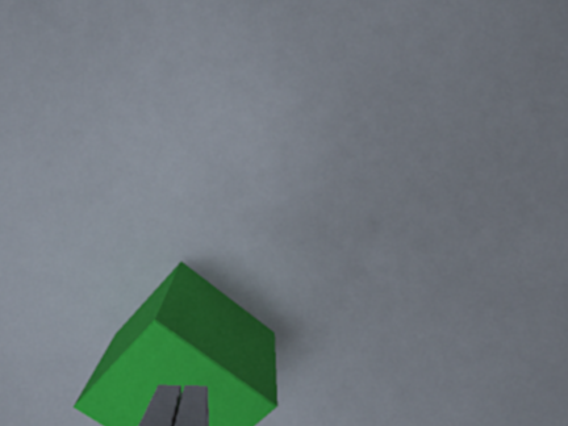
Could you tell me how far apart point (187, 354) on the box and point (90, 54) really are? approx. 15.4 cm
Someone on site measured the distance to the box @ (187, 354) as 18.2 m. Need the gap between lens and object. 18.2 m can't be right. It looks like about 18.2 cm.
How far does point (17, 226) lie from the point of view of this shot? approx. 22.3 cm
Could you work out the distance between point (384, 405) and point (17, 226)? approx. 26.3 cm
